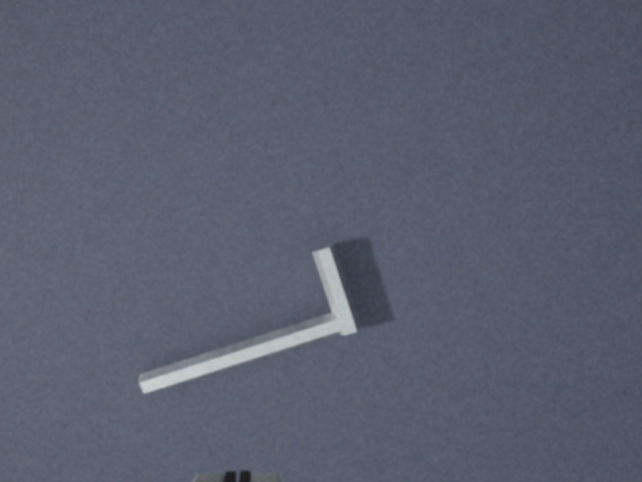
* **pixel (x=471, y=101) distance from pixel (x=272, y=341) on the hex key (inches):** 3.6
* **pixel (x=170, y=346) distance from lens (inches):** 8.1
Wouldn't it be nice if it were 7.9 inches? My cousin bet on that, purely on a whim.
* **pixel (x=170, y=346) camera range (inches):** 8.1
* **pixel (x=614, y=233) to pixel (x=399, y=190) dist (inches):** 2.6
